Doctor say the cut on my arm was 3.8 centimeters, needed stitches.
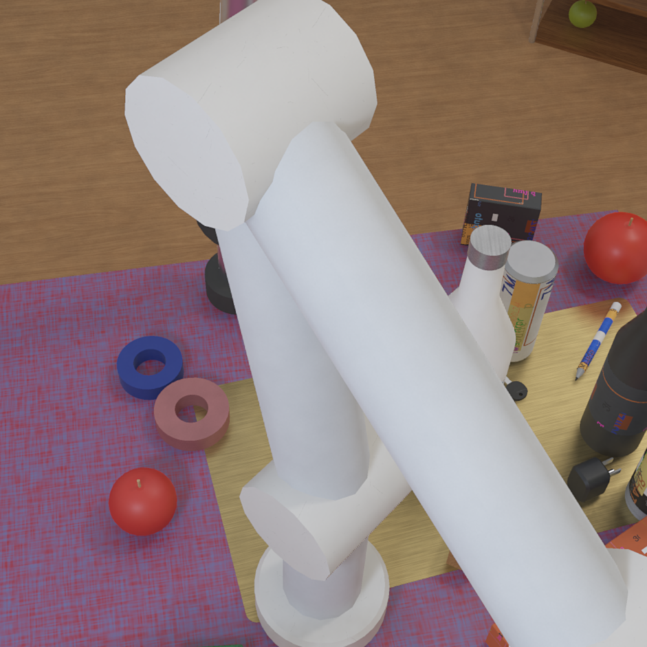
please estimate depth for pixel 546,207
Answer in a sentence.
The depth of pixel 546,207 is 253 centimeters.
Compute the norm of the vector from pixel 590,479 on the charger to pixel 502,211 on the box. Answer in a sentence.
Measured point to point, pixel 590,479 on the charger and pixel 502,211 on the box are 31 centimeters apart.
